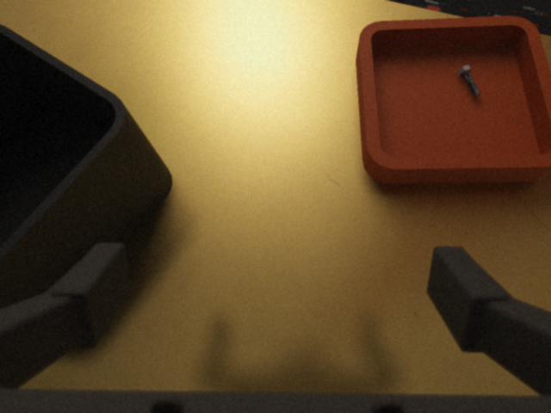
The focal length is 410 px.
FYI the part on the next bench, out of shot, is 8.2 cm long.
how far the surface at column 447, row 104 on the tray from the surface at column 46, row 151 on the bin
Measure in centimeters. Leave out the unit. 23.6
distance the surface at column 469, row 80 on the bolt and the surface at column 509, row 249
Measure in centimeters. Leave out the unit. 9.9
